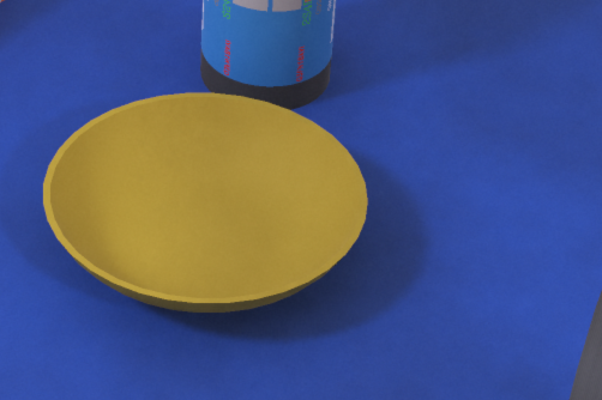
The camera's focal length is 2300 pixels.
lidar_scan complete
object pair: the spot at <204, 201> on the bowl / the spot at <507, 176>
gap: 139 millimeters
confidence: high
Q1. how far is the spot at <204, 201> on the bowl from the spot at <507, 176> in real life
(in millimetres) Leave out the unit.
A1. 139

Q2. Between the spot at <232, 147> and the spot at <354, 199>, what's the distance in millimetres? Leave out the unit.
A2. 72

